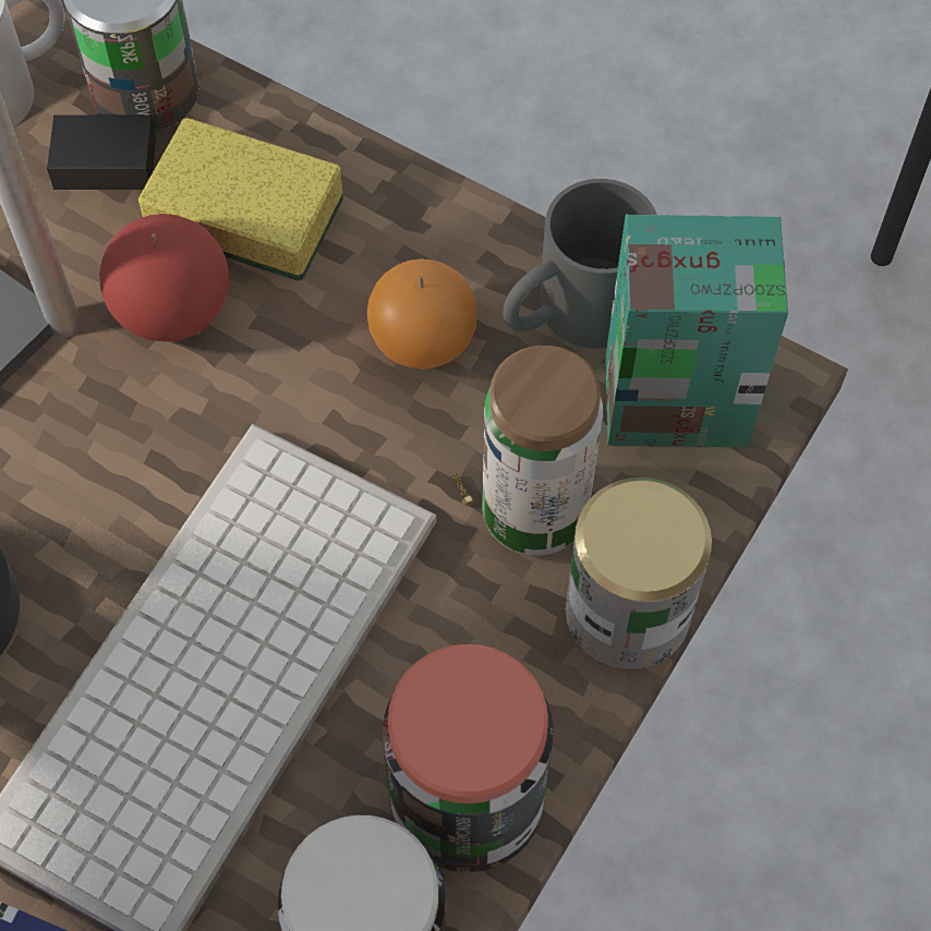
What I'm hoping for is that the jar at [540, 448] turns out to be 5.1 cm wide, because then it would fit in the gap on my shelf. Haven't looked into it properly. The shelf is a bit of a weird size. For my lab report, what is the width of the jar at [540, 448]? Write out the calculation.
Distance from the camera ≈ 99.7 cm
Edges: (484, 448), (597, 451)
Size in the image = √((597 − 484)² + (451 − 448)²) = 113 px
Focal length ≈ 1820 px
Actual size = distance from the camera × size in the image / focal length = 99.7 × 113 / 1820 = 6.2 cm
